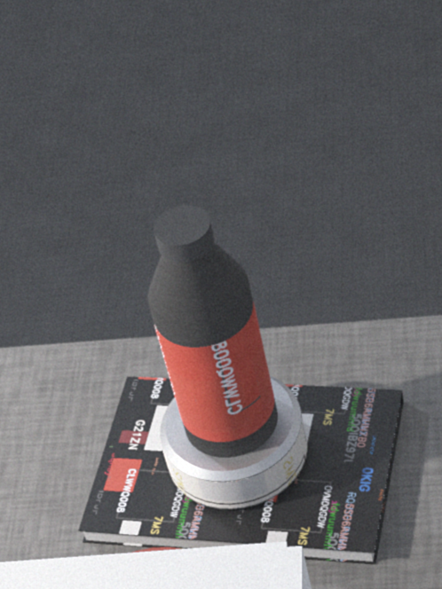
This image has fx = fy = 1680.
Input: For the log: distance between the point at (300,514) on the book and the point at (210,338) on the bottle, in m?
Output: About 0.141 m apart.
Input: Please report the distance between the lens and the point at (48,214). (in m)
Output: The depth is 2.579 m.
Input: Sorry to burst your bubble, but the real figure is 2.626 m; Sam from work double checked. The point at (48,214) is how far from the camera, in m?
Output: It's 2.626 m away.
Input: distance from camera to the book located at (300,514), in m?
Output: It's 0.999 m away.
